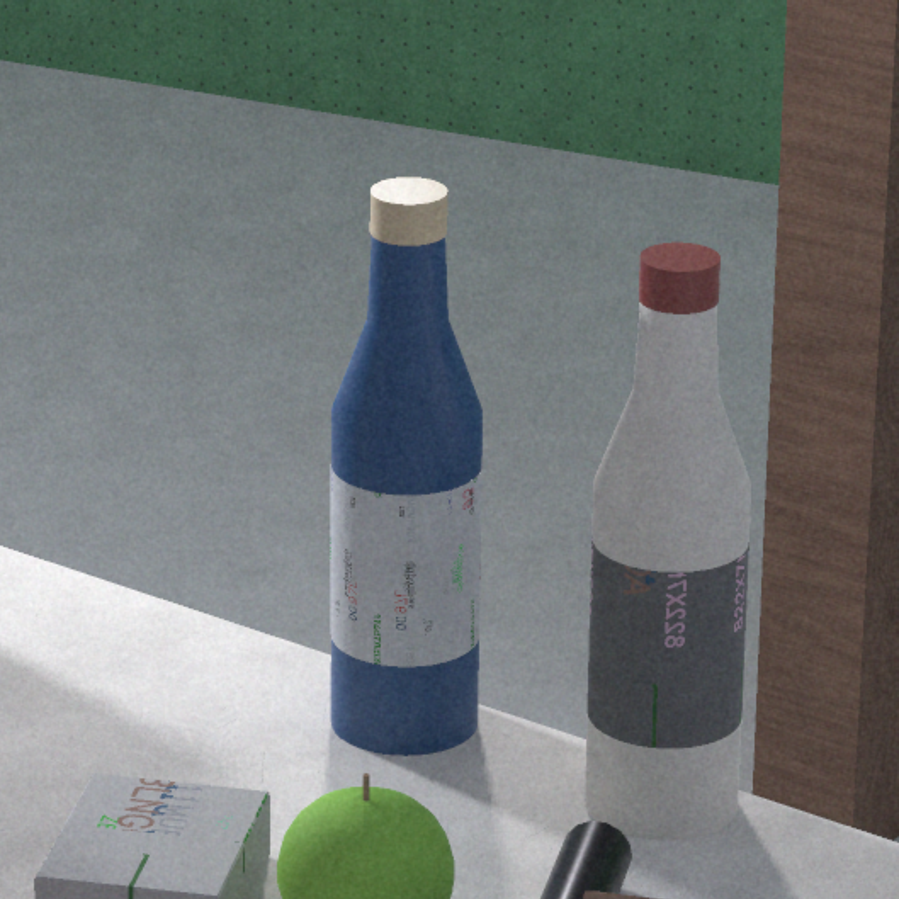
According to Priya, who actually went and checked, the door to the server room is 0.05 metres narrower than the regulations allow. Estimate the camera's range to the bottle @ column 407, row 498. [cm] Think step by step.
True size ~ 5.9 cm
Edge pixels: (332, 466), (481, 466)
Apparent size = 481 - 332 = 149 px
Focal length ~ 4640 px
Depth = focal length * true size / apparent size = 4640 * 5.9 / 149 = 183.7 cm
